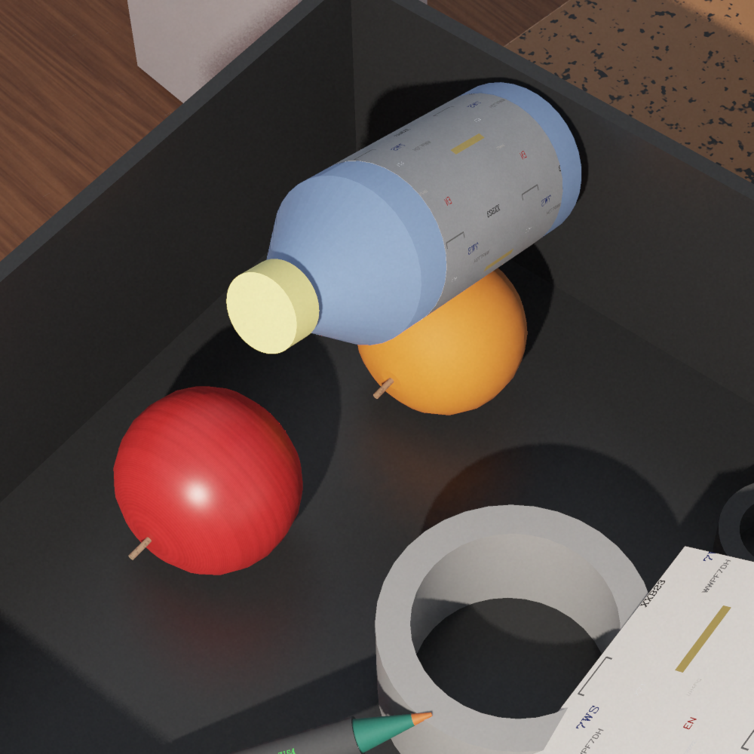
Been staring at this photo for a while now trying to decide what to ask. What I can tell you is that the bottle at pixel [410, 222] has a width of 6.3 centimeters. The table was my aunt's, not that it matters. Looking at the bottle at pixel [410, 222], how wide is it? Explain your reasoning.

True size = 6.3 cm (as stated)
So the width is 6.3 cm.
